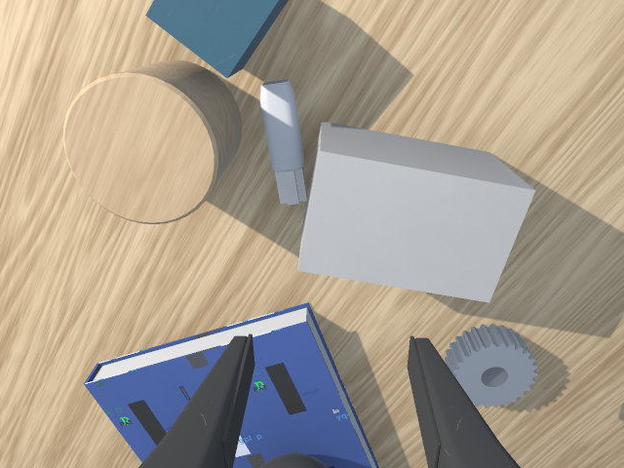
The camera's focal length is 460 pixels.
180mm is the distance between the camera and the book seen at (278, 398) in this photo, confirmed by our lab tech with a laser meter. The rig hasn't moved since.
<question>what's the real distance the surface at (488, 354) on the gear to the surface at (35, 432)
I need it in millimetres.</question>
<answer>about 202mm</answer>
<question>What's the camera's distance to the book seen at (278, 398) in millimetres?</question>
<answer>180mm</answer>
